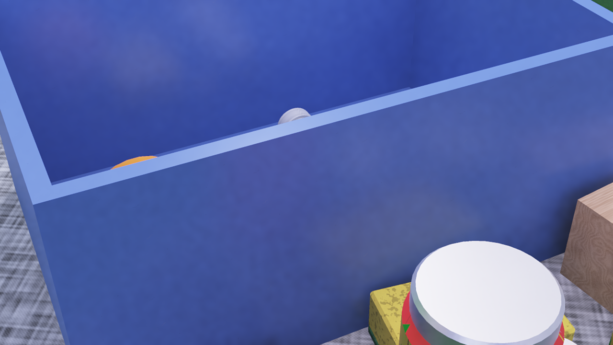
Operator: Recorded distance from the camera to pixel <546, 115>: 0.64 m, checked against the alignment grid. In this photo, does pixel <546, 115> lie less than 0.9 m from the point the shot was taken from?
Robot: yep
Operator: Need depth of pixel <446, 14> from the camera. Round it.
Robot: roughly 0.88 m
